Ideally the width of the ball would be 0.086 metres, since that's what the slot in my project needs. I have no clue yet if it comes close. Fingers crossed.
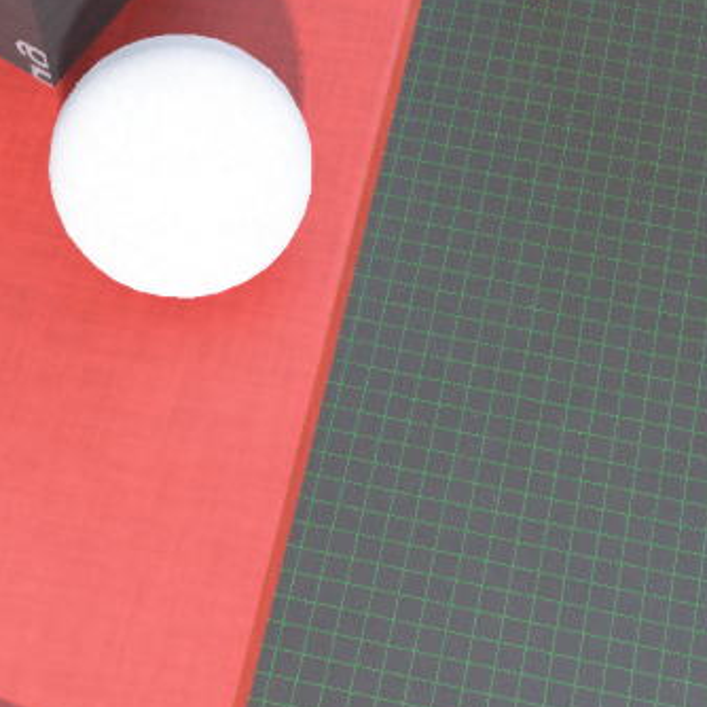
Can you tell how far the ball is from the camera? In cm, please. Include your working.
Physical size ≈ 5.4 cm
Edges: (49, 165), (310, 165)
Apparent size = 310 − 49 = 261 px
Focal length ≈ 1670 px
Depth = focal length × physical size / apparent size = 1670 × 5.4 / 261 = 34.6 cm
